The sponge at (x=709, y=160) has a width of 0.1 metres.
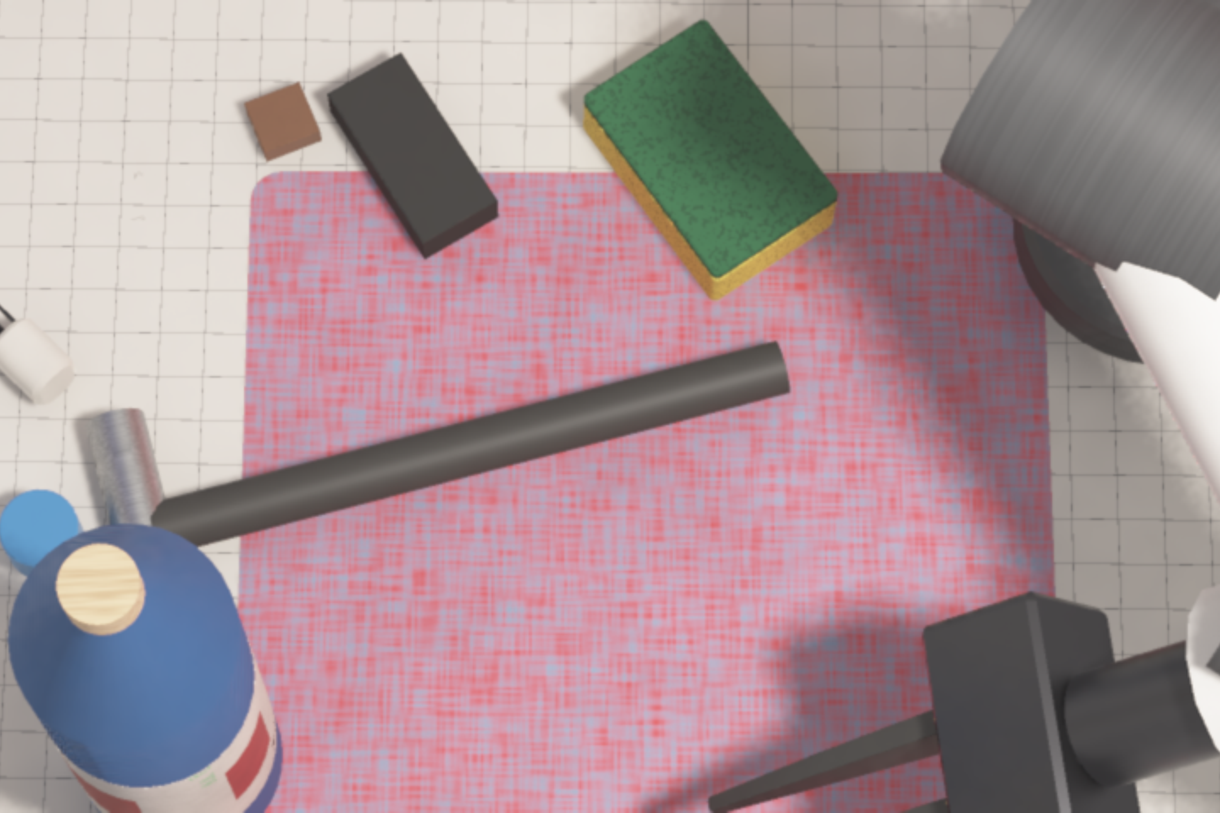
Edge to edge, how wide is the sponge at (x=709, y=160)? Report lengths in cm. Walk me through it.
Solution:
Physical size = 10.0 cm (as stated)
There's nothing to calculate: the width is 10.0 cm.
